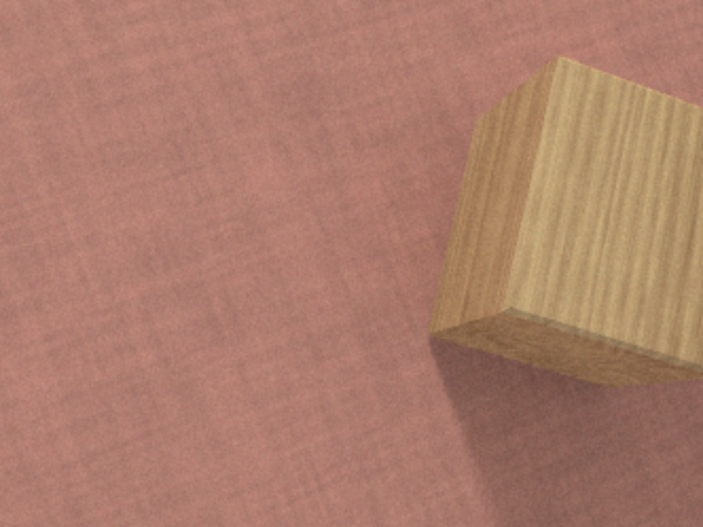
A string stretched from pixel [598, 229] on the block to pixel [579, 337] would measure 23 mm.
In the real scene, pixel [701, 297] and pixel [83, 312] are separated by 138 mm, point to point.
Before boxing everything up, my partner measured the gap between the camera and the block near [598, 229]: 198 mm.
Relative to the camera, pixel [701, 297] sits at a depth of 202 mm.
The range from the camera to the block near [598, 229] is 198 mm.
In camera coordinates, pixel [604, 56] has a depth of 256 mm.
